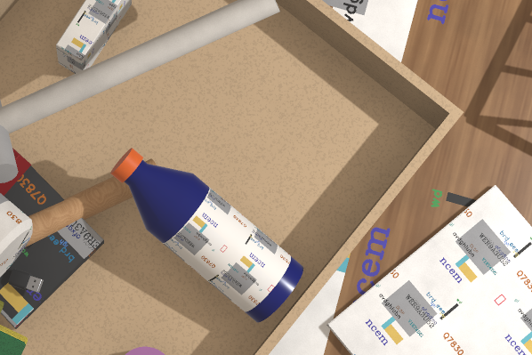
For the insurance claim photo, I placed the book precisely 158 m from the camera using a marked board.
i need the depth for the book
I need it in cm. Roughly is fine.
158 m can't be right. It looks like about 158 centimetres.
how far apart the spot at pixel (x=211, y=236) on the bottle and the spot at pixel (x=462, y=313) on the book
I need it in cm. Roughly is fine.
25 centimetres
